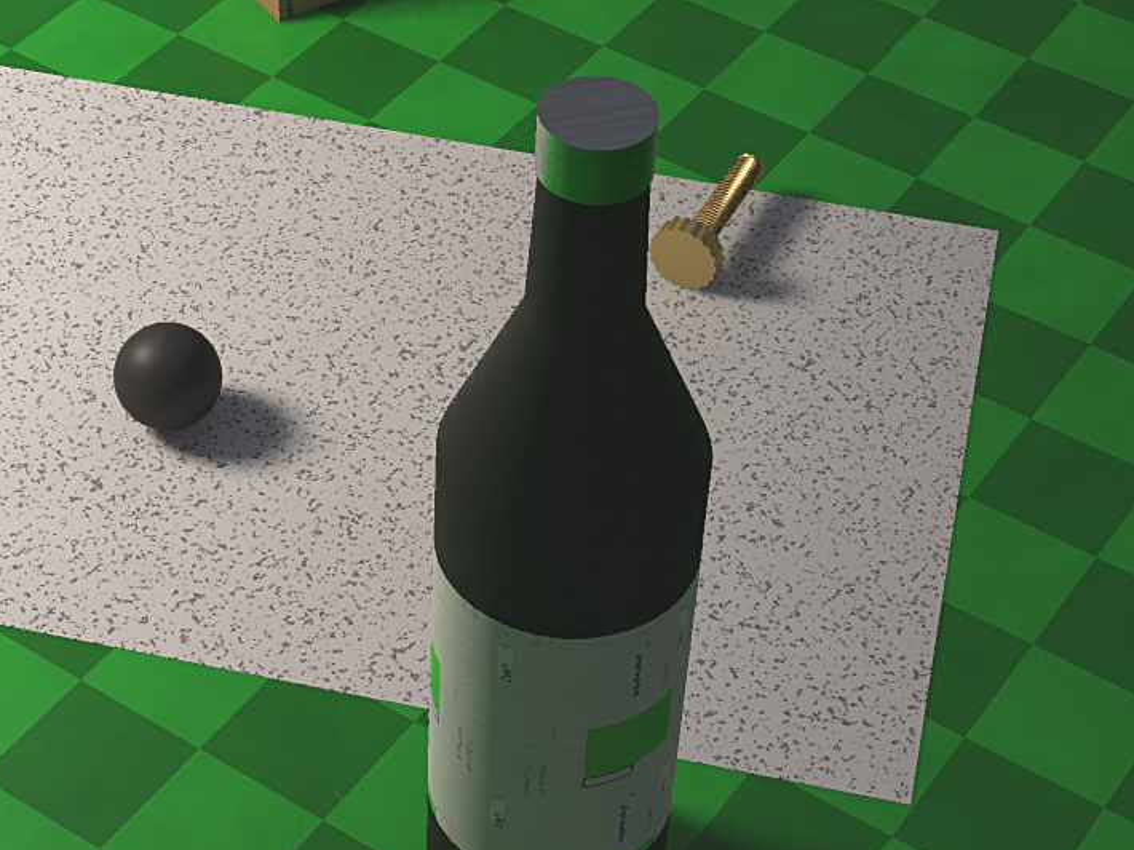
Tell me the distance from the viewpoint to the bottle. 740mm.
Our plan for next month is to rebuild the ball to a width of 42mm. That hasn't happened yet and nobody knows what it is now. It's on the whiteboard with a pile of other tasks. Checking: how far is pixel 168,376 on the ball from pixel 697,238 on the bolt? 216mm.
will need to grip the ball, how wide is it 39mm.
